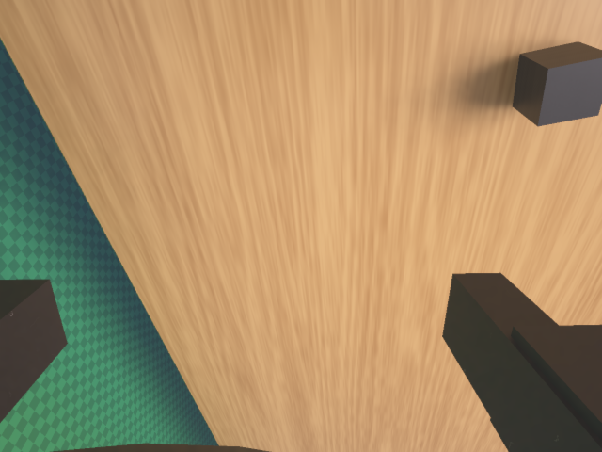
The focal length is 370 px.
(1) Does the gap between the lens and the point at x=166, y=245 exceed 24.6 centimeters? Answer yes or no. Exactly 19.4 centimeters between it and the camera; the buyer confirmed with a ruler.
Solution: no
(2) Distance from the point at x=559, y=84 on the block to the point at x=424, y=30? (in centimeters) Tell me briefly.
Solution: 4.8 centimeters
